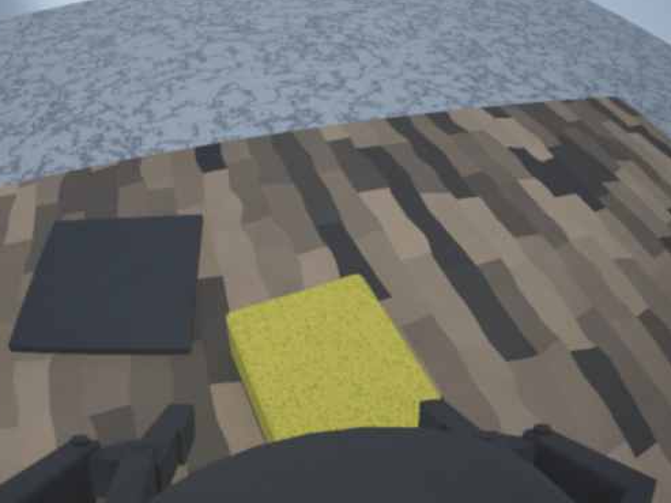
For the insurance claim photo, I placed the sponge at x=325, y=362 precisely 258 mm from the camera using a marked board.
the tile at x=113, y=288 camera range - 330 mm
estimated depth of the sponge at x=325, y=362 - 258 mm
